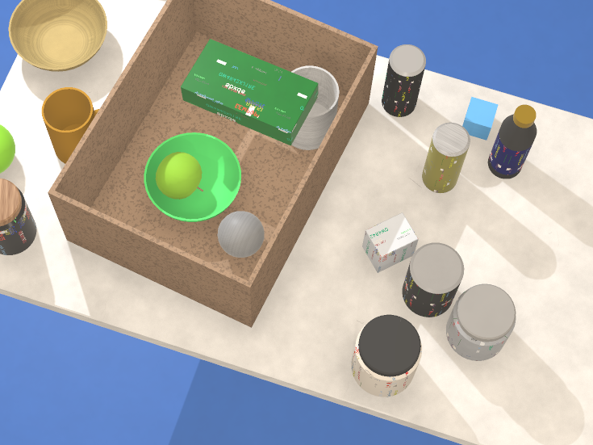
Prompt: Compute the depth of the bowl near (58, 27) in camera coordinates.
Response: The bowl near (58, 27) sits 1.9 meters from the camera.

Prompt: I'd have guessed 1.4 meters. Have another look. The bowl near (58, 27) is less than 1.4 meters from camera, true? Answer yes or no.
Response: no

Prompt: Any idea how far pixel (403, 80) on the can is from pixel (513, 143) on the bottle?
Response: Pixel (403, 80) on the can and pixel (513, 143) on the bottle are 0.2 meters apart.

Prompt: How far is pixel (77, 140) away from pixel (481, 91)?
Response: The 3D distance between pixel (77, 140) and pixel (481, 91) comes to 0.6 meters.

